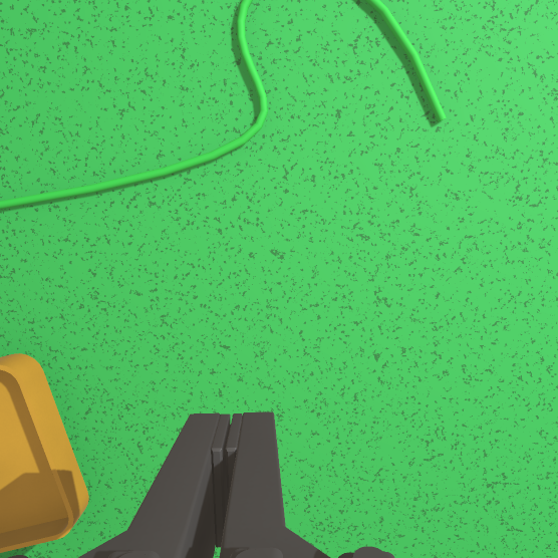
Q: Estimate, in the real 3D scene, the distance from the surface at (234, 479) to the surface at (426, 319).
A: Approximately 15 centimeters.
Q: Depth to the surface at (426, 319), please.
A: Approximately 20.5 centimeters.
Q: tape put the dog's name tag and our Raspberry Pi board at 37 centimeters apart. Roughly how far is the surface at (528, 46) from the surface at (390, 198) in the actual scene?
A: Approximately 8.5 centimeters.
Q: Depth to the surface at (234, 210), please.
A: Approximately 20 centimeters.
